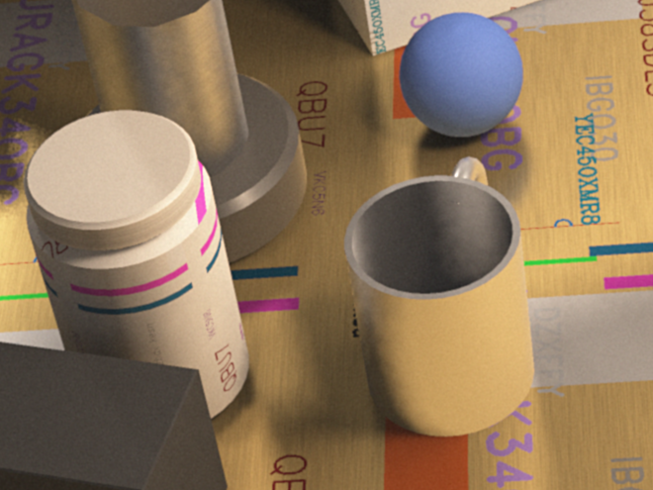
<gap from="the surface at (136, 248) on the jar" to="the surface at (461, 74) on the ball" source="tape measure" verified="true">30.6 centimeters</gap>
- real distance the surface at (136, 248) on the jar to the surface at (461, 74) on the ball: 30.6 centimeters
